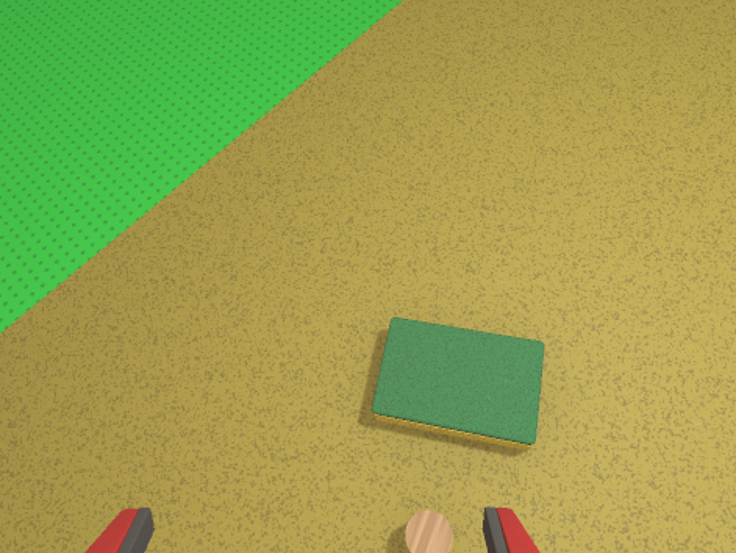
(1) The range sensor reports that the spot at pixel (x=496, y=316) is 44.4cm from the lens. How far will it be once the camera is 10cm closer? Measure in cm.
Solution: It works out to 34.4cm.
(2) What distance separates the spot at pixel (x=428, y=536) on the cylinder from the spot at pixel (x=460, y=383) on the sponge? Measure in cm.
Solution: Straight line: 10cm.
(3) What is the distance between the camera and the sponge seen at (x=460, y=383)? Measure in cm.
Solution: 39.6cm from the camera.
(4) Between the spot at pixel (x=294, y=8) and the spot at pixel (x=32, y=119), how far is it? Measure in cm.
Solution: Straight line: 85.7cm.
